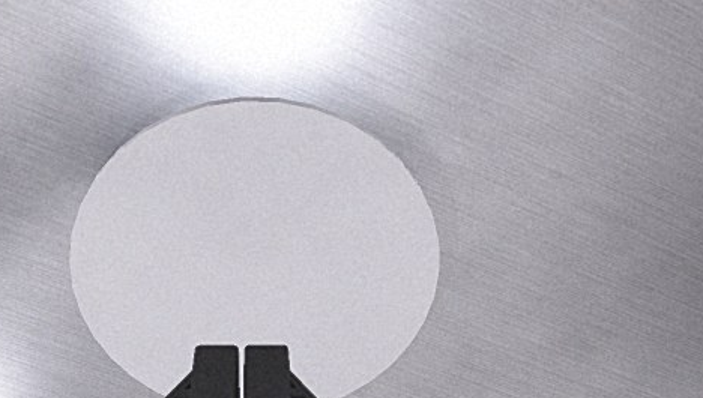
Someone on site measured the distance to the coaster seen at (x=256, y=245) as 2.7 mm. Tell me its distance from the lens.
I think there's been a mix-up: it looks like 164 mm, not 2.7 mm.
